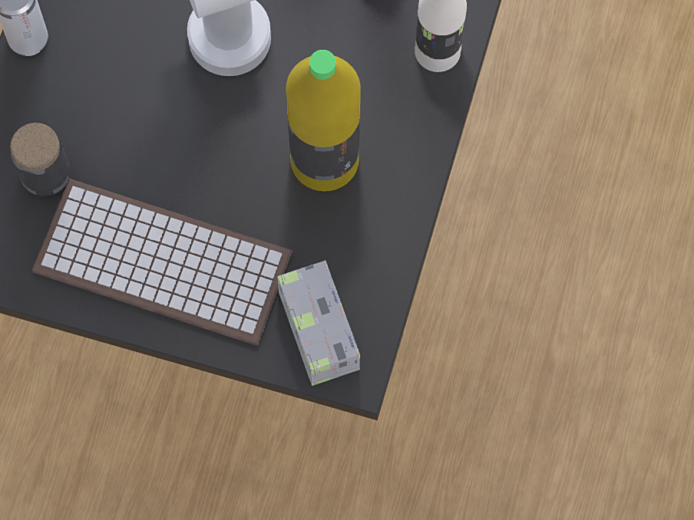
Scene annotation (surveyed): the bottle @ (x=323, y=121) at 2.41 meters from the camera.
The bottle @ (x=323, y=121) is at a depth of 2.41 meters.
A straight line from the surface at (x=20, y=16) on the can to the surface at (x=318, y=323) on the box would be 0.54 meters long.
